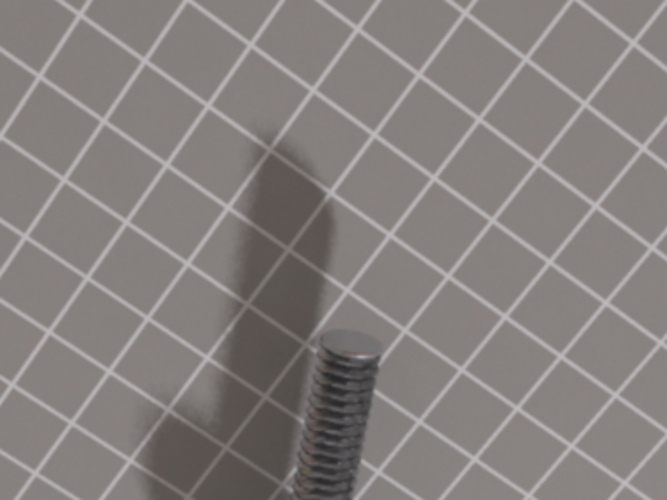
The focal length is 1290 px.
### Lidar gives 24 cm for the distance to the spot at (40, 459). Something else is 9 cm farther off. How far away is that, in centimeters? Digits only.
33

